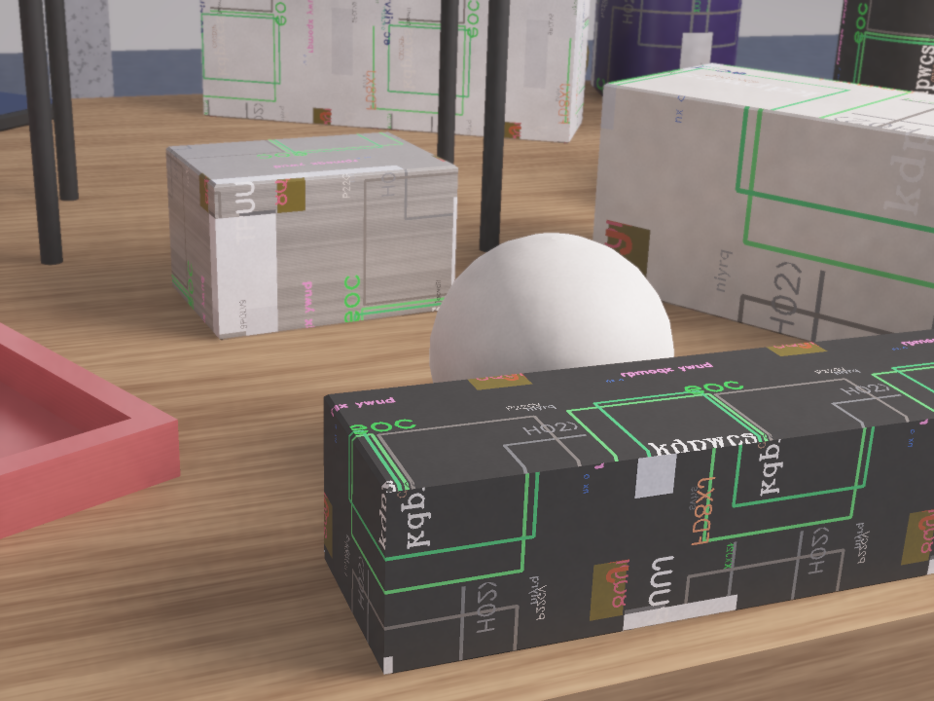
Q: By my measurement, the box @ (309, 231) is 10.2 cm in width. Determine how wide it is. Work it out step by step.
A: True size ≈ 10.2 cm (as stated)
No estimate is needed, so the answer is 10.2 cm.
